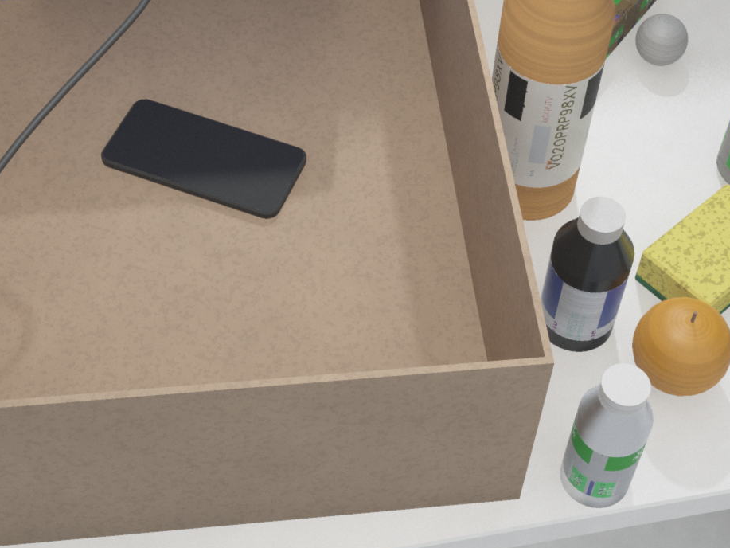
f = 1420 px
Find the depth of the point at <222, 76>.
I'd say 115.3 cm.
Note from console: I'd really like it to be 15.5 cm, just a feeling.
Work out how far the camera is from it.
115.3 cm from the camera.
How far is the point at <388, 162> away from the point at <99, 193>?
~22.3 cm
